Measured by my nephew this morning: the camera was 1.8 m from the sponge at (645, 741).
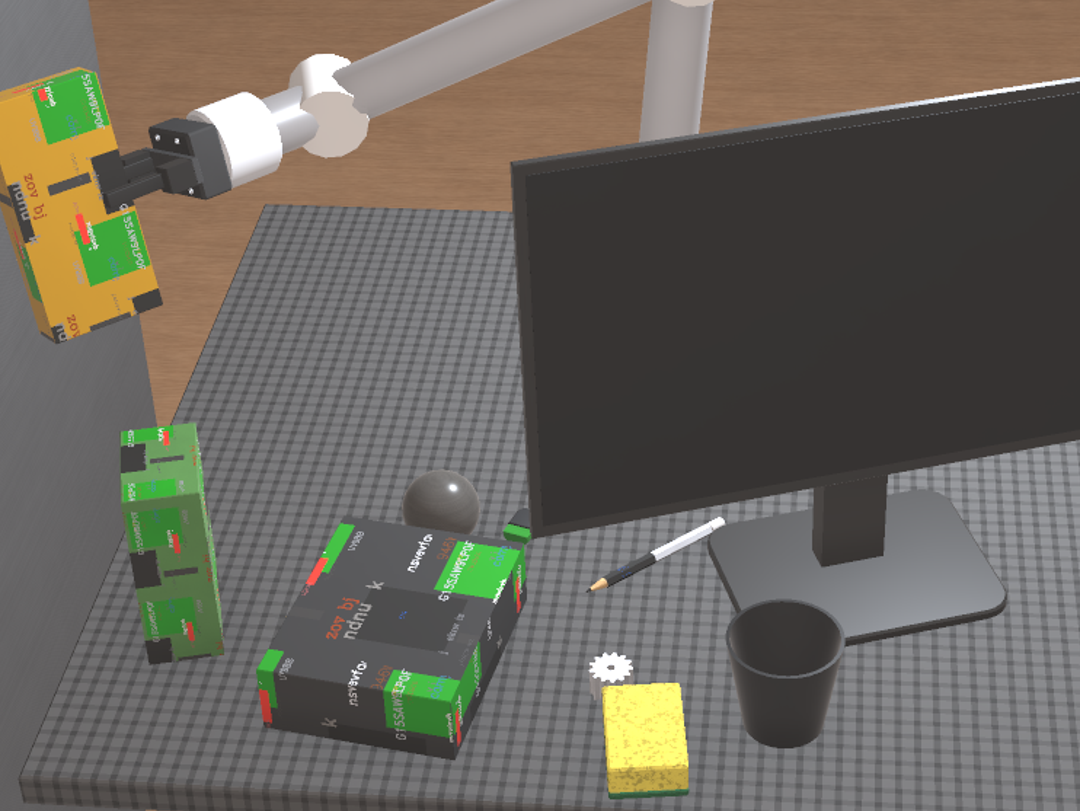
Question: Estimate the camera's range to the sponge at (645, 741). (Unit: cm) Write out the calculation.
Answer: Depth ≈ 180.0 cm, as given
Answer: 180.0 cm
